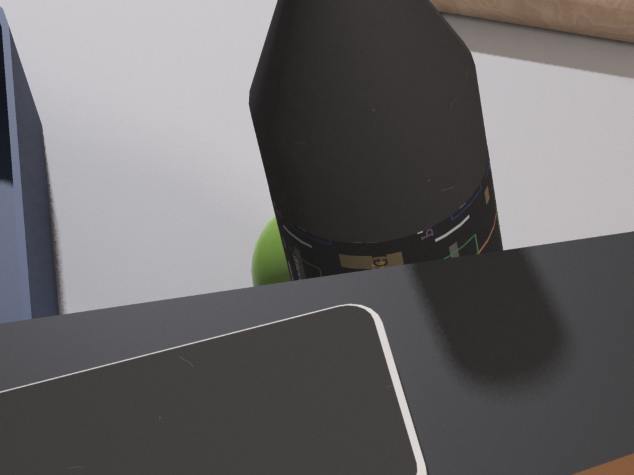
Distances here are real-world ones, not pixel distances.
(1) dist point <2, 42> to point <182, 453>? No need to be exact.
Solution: 48 cm.
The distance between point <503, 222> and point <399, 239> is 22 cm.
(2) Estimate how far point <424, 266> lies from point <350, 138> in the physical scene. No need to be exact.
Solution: 9 cm.
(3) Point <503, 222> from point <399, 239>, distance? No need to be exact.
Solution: 22 cm.
